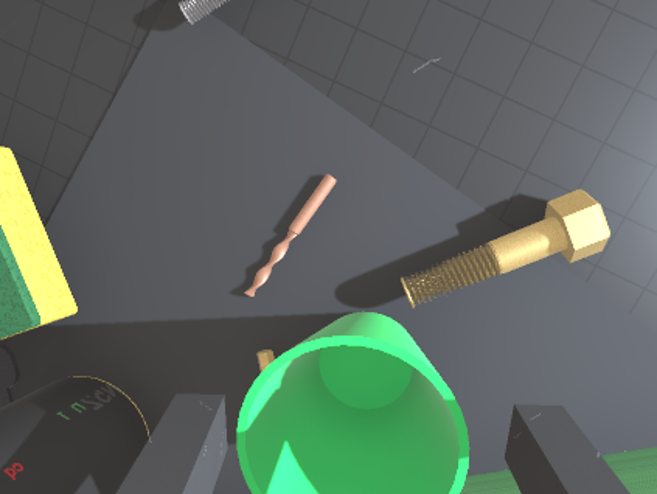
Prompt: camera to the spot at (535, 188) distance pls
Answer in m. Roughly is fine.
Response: 0.22 m

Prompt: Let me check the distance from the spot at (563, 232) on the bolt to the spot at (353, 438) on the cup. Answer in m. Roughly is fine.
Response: 0.13 m

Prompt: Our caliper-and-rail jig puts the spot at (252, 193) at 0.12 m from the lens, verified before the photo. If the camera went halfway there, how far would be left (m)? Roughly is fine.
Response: 0.06 m

